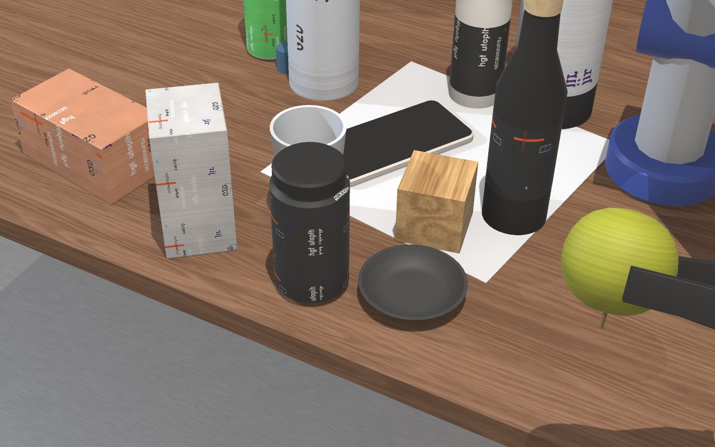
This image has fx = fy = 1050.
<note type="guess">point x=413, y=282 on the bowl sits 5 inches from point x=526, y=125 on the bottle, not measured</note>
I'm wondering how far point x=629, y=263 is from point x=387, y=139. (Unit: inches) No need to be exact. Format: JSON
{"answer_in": 20}

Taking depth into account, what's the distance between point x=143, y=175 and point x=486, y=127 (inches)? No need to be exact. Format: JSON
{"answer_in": 14}

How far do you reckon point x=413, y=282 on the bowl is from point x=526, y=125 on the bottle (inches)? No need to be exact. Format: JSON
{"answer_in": 6}

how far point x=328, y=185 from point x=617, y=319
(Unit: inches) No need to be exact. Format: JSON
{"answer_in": 11}

